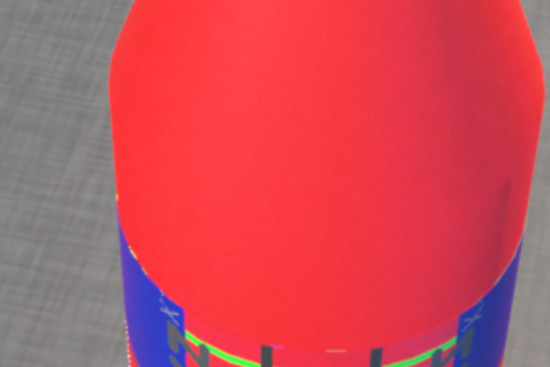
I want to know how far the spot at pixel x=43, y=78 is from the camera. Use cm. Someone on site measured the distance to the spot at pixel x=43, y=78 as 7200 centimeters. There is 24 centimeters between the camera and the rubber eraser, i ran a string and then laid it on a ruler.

Roughly 46 centimeters. The 7200 centimeters figure must have the wrong number or unit.

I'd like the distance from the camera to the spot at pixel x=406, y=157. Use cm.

24.4 centimeters.

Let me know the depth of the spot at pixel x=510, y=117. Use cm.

25.3 centimeters.

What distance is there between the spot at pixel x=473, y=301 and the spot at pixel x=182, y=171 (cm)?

4.7 centimeters.

